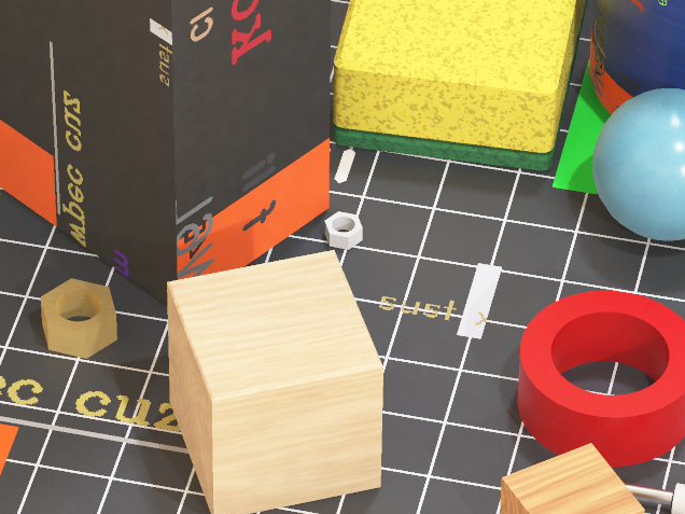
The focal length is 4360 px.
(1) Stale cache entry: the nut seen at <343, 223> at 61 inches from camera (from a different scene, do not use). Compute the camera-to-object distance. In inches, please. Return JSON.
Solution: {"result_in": 48.8}
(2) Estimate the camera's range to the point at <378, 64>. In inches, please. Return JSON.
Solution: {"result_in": 49}
